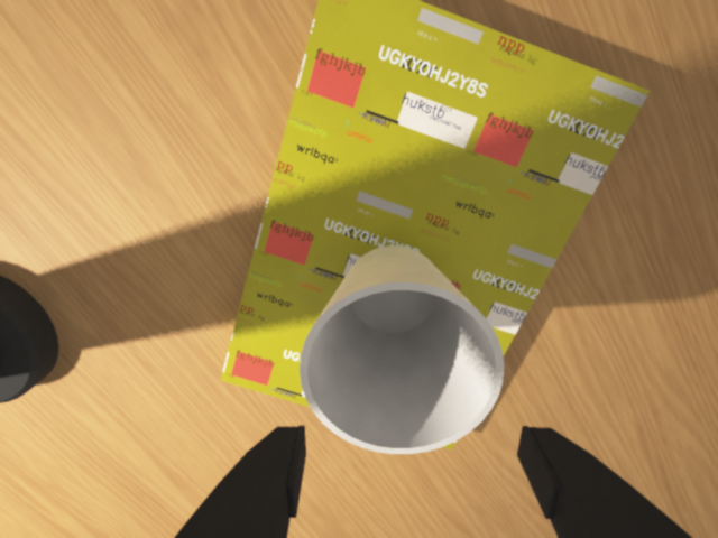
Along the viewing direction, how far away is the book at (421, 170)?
~20.5 cm
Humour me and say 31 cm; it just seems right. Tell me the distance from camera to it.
~20.5 cm
